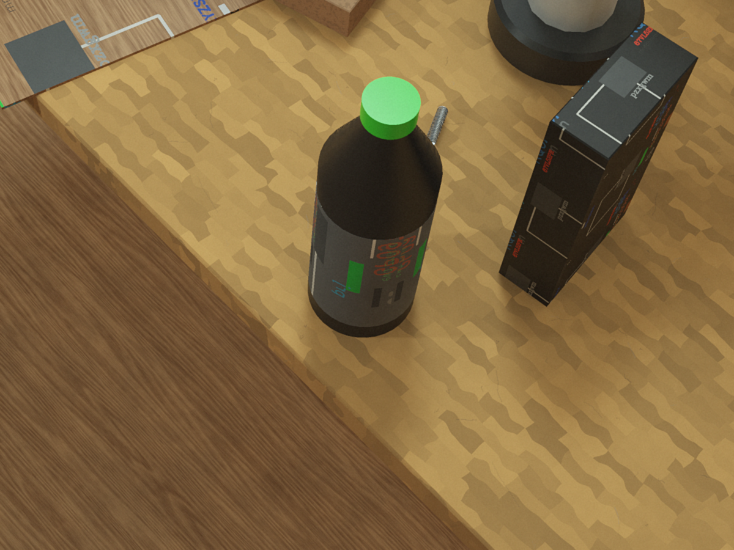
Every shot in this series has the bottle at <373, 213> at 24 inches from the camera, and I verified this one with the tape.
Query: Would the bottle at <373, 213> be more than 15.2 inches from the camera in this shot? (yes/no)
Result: Yes.
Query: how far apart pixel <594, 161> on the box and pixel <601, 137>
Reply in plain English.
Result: I get 0.4 inches.
